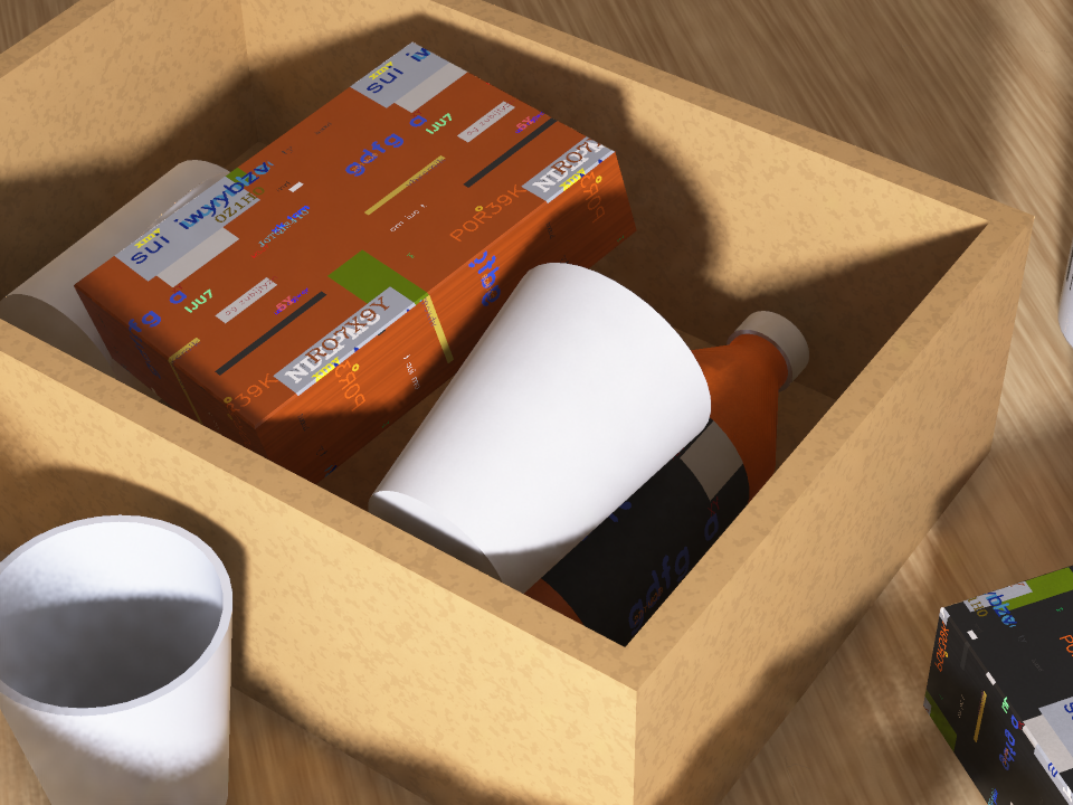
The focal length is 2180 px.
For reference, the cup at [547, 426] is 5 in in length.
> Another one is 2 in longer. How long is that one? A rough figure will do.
7 in
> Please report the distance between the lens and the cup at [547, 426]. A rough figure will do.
33 in
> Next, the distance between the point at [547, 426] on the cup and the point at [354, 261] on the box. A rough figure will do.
6 in
